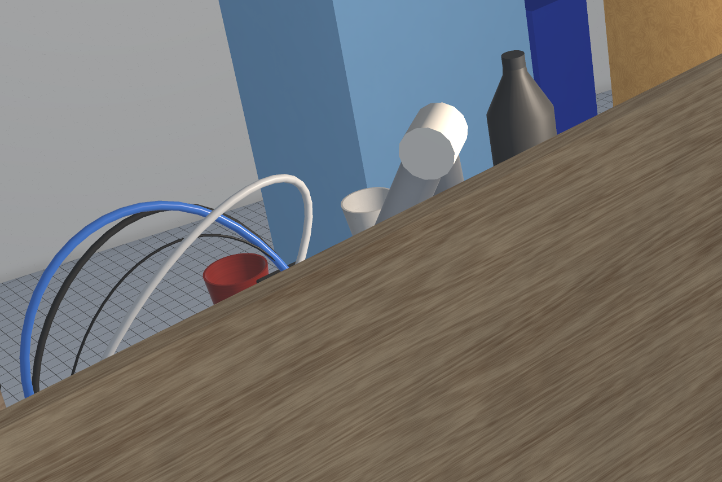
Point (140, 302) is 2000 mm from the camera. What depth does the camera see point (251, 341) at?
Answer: 1158 mm.
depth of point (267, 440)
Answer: 1198 mm.
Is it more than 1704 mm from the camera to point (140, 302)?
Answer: Yes.
